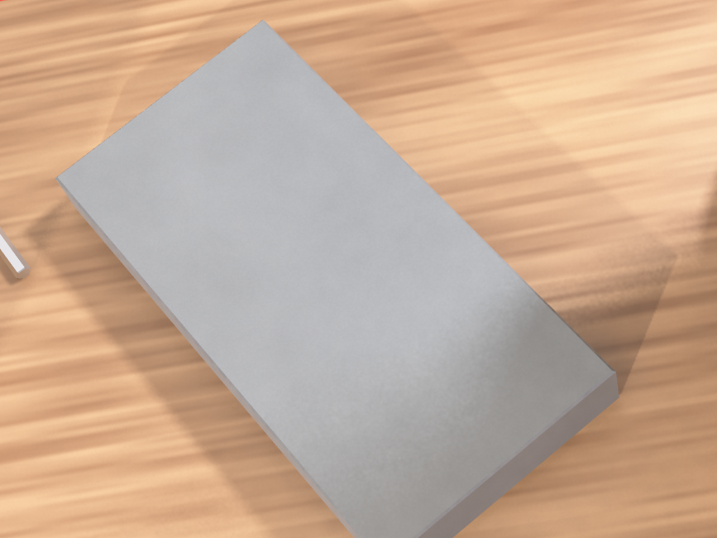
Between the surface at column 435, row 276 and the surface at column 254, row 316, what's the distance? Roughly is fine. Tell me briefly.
Somewhere around 6 centimeters.
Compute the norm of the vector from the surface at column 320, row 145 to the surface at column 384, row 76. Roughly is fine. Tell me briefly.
roughly 5 centimeters
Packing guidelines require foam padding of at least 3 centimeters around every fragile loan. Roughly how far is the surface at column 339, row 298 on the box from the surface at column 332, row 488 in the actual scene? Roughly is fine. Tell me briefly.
That's roughly 6 centimeters.
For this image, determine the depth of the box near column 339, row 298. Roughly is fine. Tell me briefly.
I'd say 56 centimeters.
